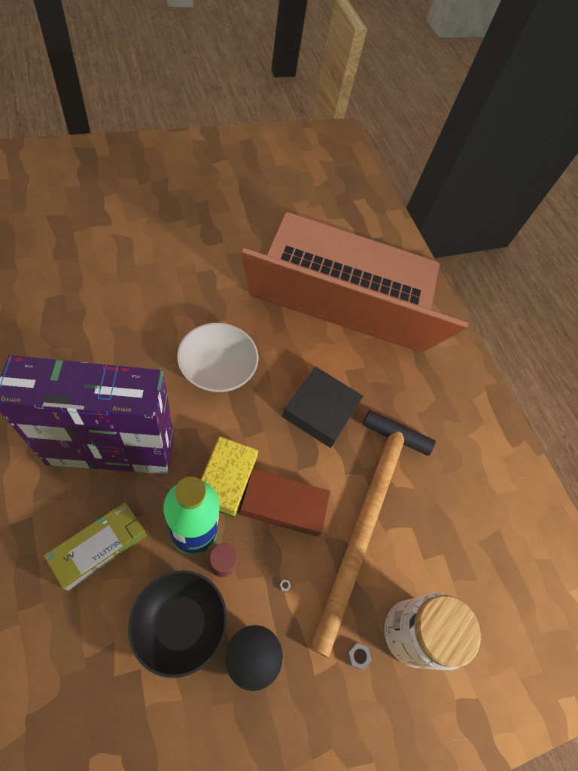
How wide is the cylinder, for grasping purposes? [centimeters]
3.3
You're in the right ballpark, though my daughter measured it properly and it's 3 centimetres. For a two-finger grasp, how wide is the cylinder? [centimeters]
3
